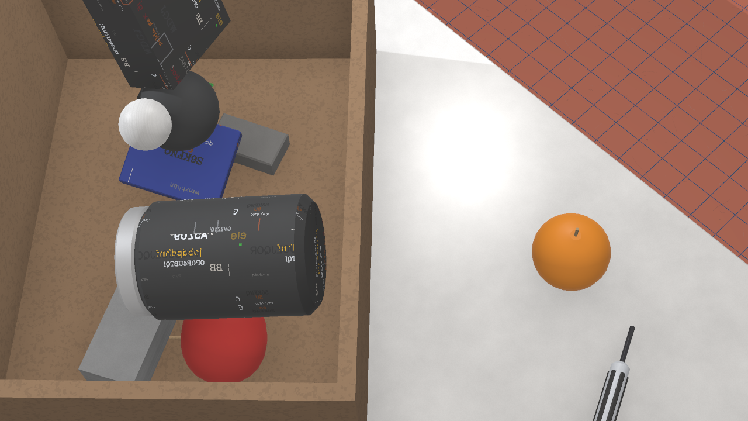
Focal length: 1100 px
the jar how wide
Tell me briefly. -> roughly 8.5cm
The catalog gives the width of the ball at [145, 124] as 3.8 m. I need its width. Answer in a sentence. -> I think there's been a mix-up: it looks like 3.8cm, not 3.8 m.
